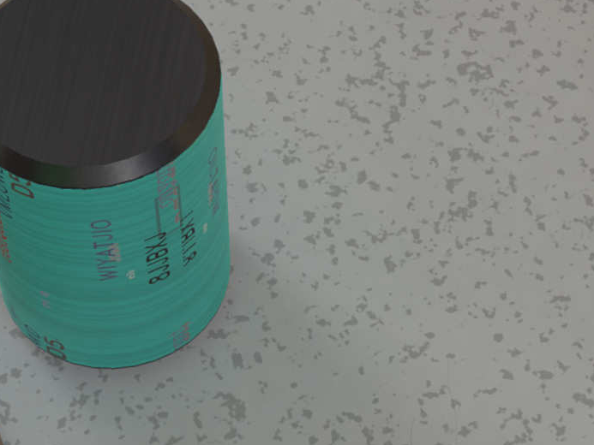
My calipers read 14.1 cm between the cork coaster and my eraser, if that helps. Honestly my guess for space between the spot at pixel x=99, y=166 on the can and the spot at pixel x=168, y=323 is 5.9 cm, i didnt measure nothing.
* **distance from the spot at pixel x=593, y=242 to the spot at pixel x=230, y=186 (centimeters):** 12.1
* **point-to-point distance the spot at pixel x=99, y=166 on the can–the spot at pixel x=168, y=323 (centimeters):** 8.7
